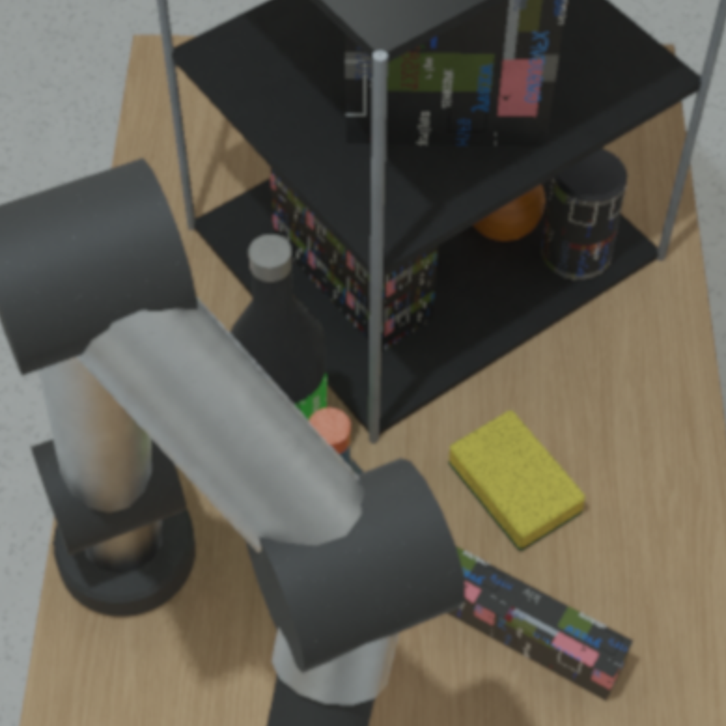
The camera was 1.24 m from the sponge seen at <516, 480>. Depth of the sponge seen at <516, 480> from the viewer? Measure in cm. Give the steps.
Distance from the camera ≈ 124.0 cm (your figure)
There's nothing to calculate: the depth is 124.0 cm.
